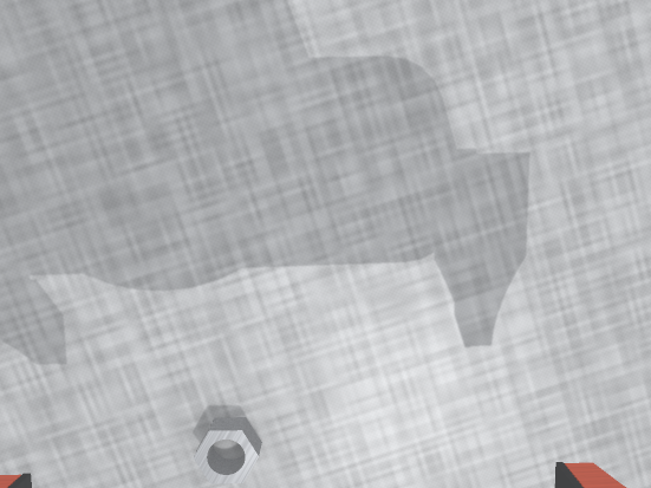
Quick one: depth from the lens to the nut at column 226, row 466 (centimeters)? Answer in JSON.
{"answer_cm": 16}
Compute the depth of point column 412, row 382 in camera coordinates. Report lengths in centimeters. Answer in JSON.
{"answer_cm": 16.1}
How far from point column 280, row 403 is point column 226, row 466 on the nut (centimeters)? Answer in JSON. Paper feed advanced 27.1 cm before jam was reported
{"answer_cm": 2.4}
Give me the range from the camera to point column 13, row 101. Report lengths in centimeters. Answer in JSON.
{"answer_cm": 15}
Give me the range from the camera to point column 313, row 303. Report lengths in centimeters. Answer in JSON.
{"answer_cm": 15.8}
